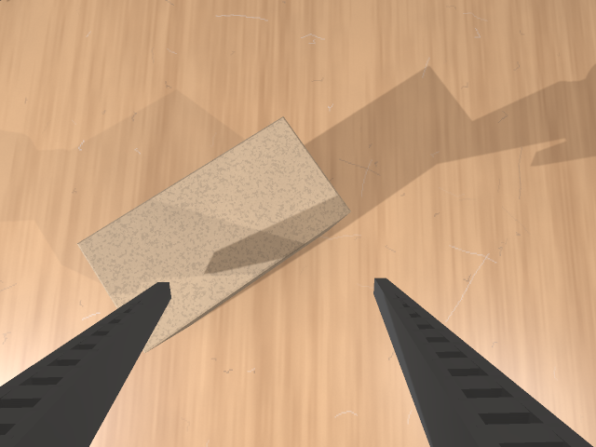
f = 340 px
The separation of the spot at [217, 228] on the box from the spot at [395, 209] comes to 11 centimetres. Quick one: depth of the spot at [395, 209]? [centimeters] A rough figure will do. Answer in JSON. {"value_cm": 19}
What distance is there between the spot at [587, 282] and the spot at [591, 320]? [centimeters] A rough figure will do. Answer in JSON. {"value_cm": 2}
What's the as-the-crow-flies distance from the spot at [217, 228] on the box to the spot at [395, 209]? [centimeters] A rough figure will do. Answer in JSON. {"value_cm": 11}
